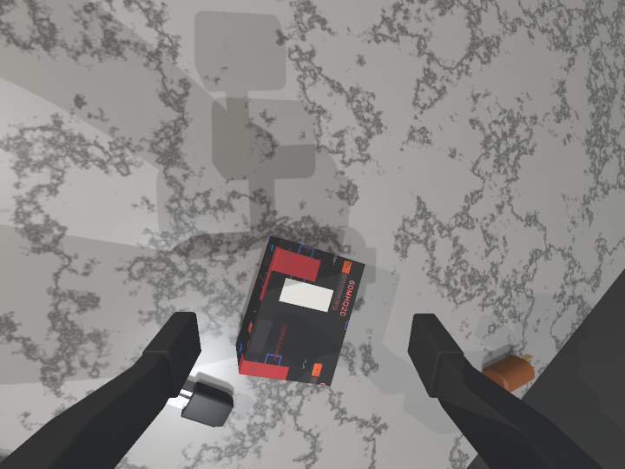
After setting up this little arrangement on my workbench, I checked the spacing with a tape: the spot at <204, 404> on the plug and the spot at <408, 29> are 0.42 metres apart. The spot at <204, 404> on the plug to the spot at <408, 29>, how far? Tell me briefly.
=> I get 0.42 metres.
